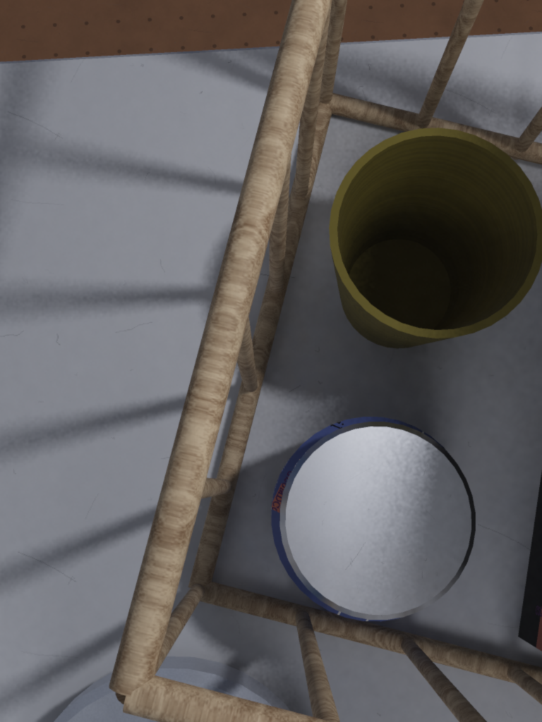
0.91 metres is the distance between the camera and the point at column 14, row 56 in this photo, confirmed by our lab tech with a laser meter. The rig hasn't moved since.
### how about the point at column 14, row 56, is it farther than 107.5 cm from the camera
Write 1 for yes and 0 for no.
0

